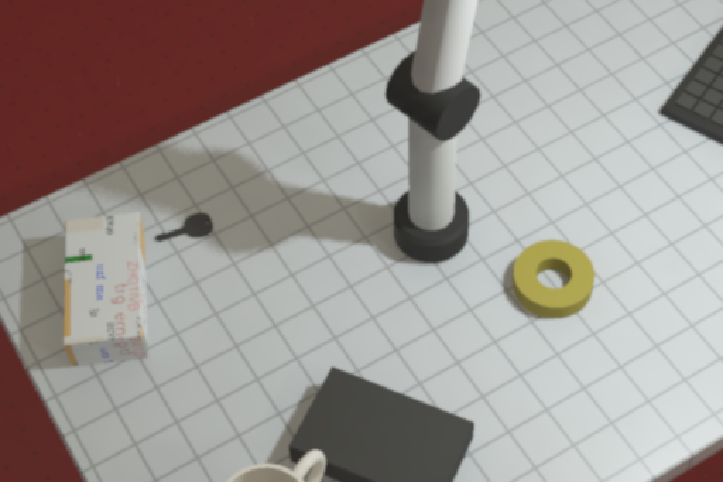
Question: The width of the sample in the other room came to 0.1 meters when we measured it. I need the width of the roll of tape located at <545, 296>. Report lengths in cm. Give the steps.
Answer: Depth ≈ 126.3 cm
Edge pixels: (513, 279), (593, 279)
Size in the image = 593 - 513 = 80 px
Focal length ≈ 1430 px
Physical size = depth × size in the image / focal length = 126.3 × 80 / 1430 = 7.1 cm
